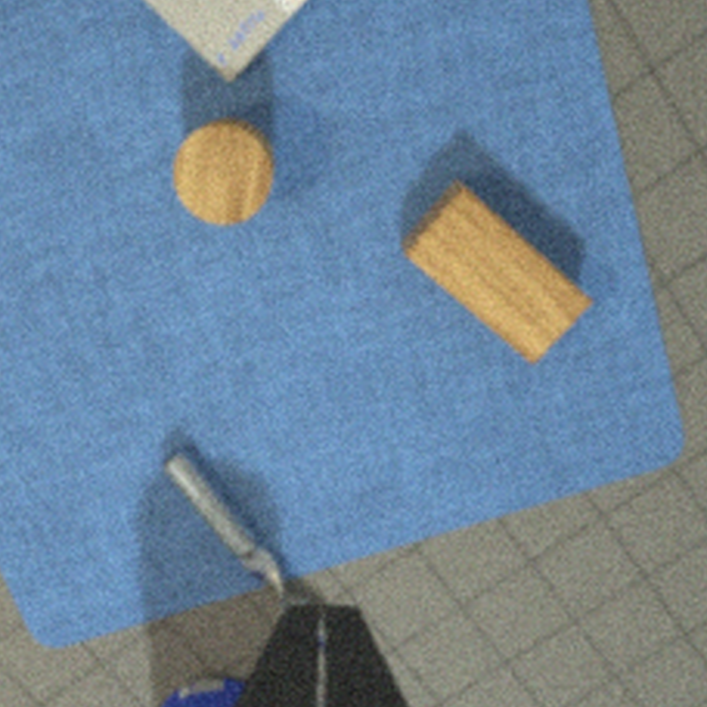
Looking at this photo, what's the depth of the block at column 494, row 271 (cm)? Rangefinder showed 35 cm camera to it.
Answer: 35
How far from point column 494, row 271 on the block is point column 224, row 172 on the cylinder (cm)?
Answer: 9.8
